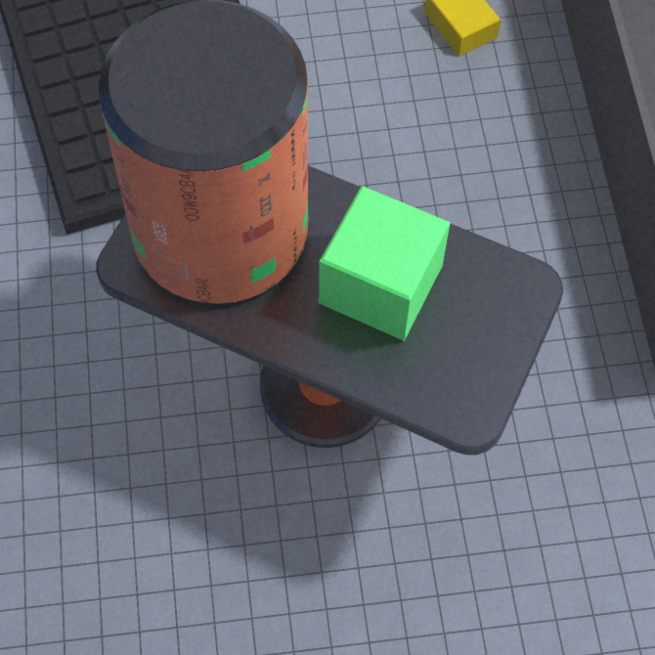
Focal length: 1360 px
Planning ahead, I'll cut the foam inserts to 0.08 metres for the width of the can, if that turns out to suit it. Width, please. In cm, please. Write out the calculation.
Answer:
Depth: about 49.0 cm
Edge pixels: (111, 151), (307, 151)
Size in pixels = 307 - 111 = 196 px
True size = depth * size in pixels / focal length = 49.0 * 196 / 1360 = 7.1 cm
